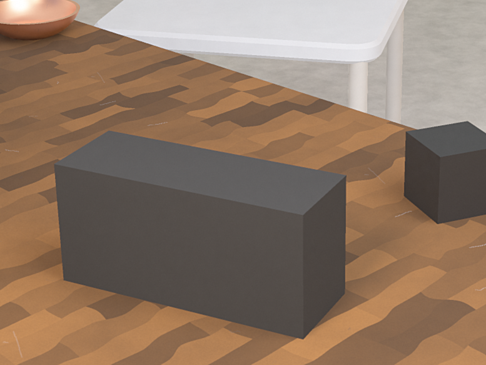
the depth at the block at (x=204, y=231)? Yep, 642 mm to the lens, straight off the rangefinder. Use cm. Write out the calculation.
Depth ≈ 64.2 cm (as stated)
No estimate is needed, so the answer is 64.2 cm.
